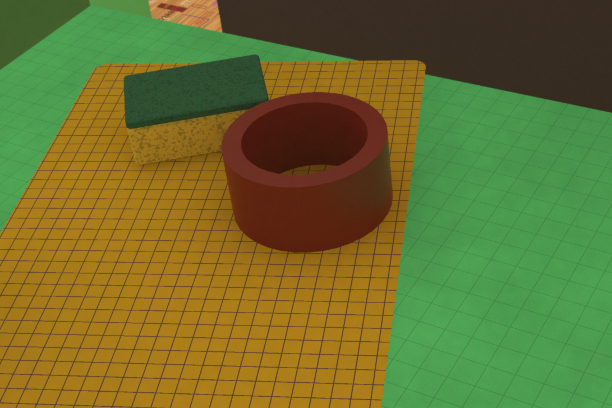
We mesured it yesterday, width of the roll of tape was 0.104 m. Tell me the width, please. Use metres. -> 0.104 m
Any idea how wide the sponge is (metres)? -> 0.101 m
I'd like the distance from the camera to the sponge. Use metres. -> 0.788 m
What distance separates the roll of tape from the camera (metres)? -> 0.687 m
